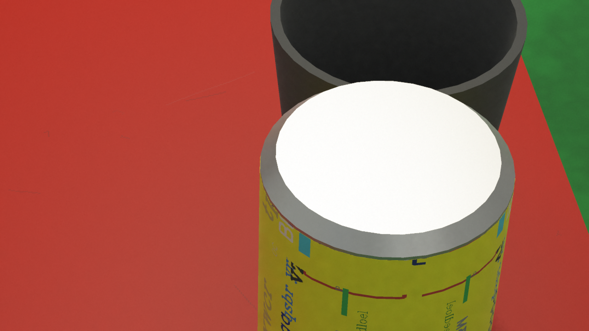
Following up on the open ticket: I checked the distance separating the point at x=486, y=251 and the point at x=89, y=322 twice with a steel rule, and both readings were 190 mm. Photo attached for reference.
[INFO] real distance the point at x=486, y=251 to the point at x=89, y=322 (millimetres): 190
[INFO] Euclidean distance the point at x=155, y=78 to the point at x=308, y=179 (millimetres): 250
